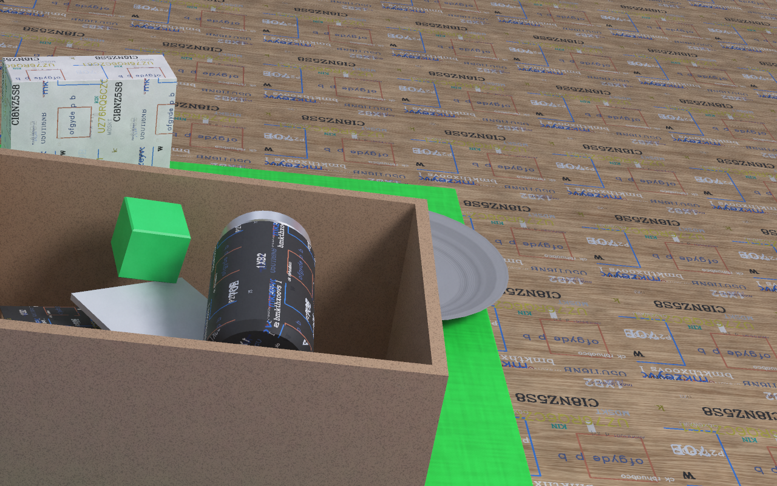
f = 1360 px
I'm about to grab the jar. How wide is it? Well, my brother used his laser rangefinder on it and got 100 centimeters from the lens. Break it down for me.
Depth = 100.0 cm (given)
Edges: (210, 273), (314, 284)
Span in pixels = sqrt((314 - 210)**2 + (284 - 273)**2) = 105 px
Actual span = depth * span in pixels / focal length = 100.0 * 105 / 1360 = 7.7 cm
